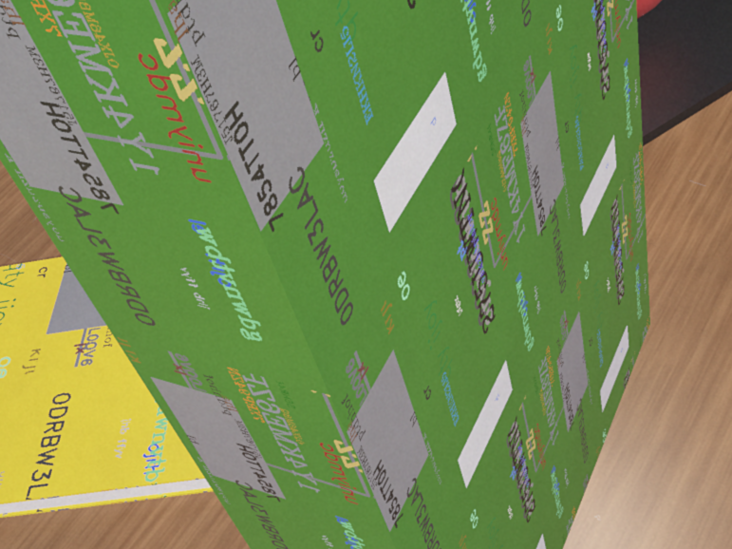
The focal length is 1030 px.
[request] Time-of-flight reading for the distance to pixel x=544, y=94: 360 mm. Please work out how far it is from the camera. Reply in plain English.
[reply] Pixel x=544, y=94 sits 360 mm from the camera.
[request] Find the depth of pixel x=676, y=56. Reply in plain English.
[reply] The camera is separated from pixel x=676, y=56 by 740 mm.
